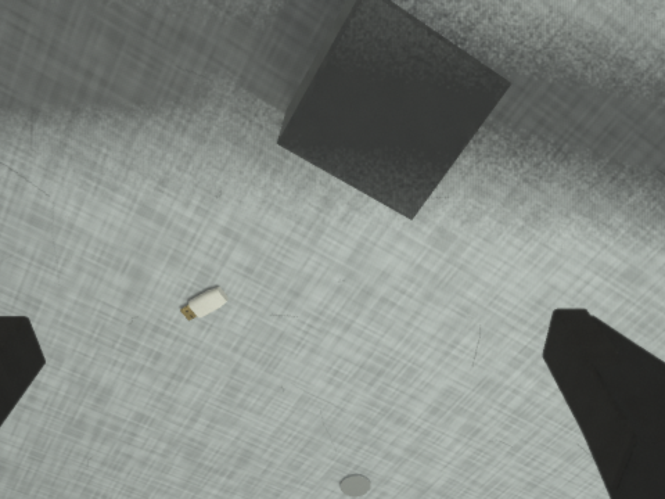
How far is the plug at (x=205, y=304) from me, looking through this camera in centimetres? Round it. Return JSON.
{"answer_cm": 27}
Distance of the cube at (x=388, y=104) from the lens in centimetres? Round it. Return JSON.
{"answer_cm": 17}
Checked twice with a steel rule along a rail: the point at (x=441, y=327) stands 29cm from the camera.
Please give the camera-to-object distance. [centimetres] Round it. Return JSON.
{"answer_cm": 29}
